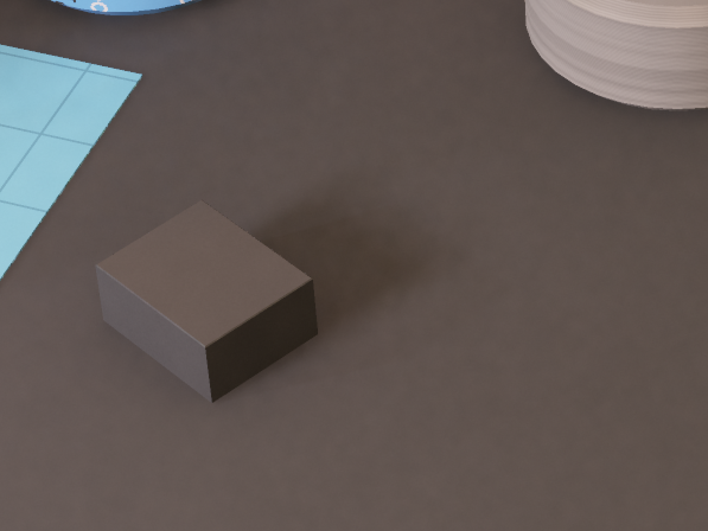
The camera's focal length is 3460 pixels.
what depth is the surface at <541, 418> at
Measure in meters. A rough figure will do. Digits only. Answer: 0.84
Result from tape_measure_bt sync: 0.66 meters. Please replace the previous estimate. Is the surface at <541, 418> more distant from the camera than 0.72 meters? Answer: No.
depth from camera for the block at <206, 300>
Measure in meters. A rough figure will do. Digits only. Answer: 0.67
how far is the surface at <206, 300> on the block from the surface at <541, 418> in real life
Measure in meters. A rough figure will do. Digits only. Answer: 0.07
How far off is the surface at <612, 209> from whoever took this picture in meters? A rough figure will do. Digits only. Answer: 0.7
